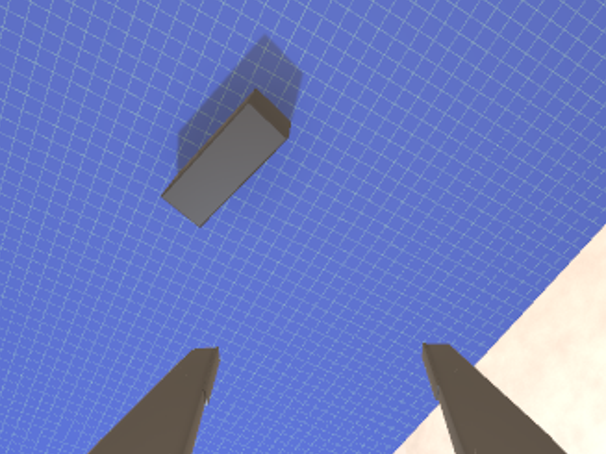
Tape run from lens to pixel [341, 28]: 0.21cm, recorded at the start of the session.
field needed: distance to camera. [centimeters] I think there's been a mix-up: it looks like 23.7cm, not 0.21cm.
